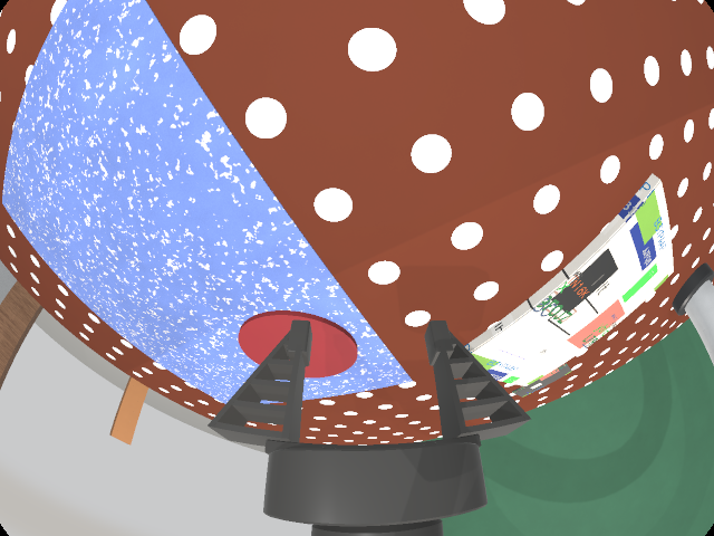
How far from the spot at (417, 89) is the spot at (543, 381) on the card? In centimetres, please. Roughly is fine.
38
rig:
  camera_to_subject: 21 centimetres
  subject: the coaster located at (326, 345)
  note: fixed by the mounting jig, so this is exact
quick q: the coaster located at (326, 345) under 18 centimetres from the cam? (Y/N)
N
